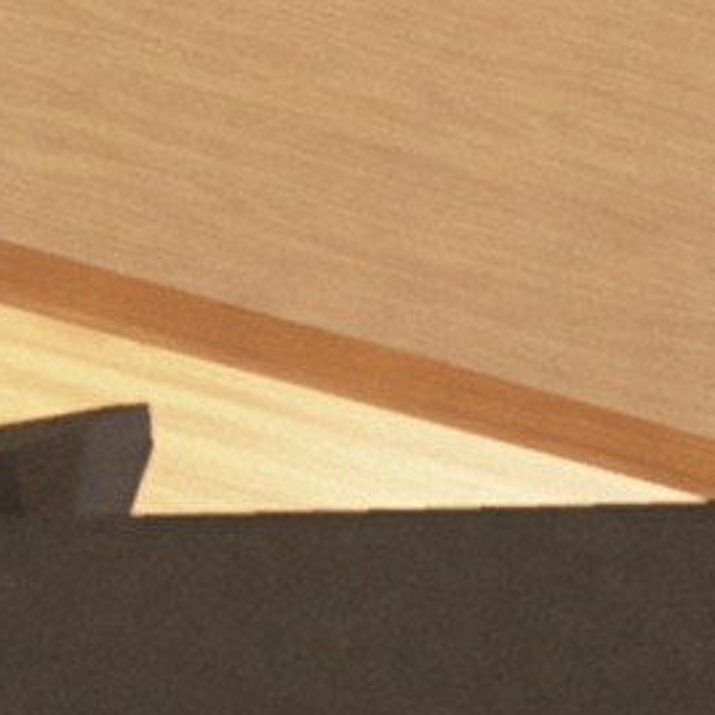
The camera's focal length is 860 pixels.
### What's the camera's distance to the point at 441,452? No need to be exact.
It's roughly 7 inches from the lens.

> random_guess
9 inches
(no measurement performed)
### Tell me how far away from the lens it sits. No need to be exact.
The camera is 7 inches from the point at 441,452.

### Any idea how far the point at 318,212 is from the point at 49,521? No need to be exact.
Straight line: 36 inches.

